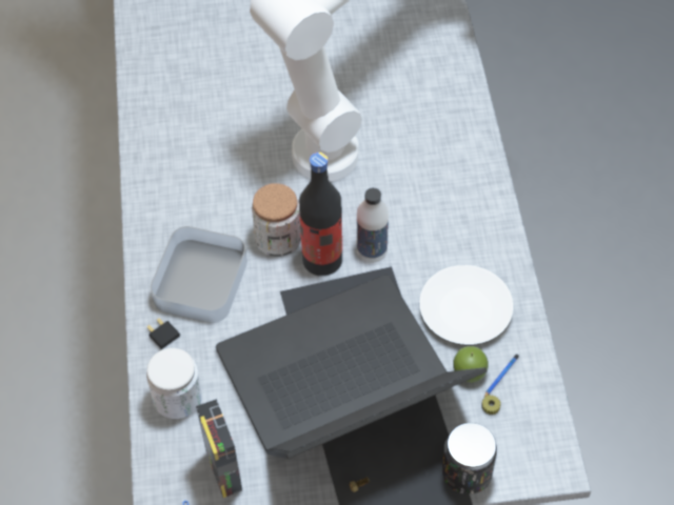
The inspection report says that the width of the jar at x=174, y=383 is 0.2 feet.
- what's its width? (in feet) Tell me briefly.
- 0.2 feet wide.
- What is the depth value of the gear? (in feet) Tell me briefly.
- 5.4 feet from the camera.
